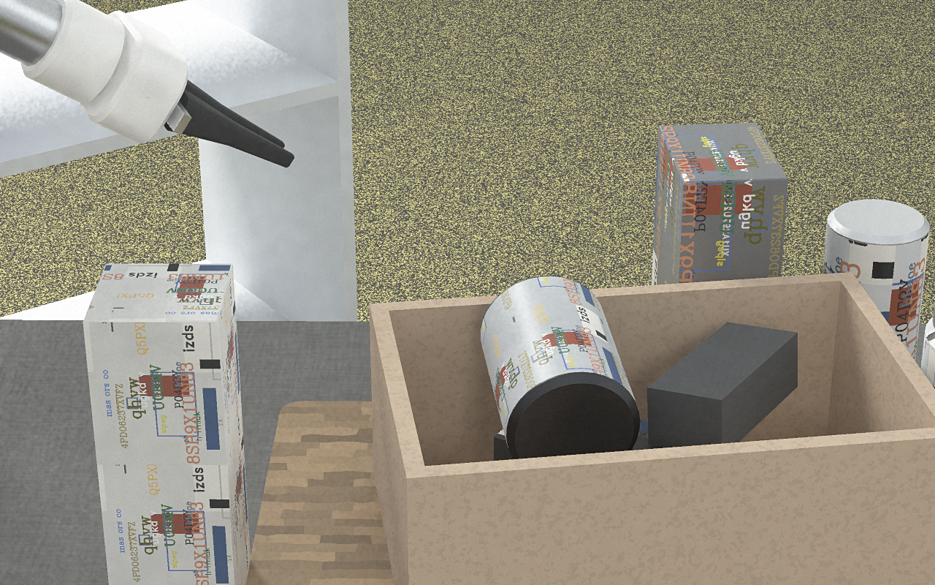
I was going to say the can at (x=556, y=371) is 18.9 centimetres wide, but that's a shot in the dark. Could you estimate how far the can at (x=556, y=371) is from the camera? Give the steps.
Actual size ≈ 7.2 cm
Opposite edges: (492, 386), (618, 354)
Size in the image = √((618 − 492)² + (386 − 354)²) = 130 px
Focal length ≈ 2020 px
Depth = focal length × actual size / size in the image = 2020 × 7.2 / 130 = 111.9 cm
